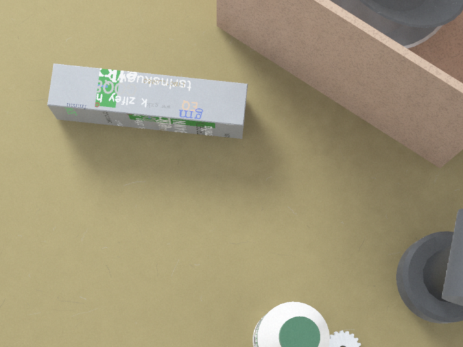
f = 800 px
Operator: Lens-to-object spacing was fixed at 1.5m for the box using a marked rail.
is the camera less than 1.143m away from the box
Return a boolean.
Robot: False
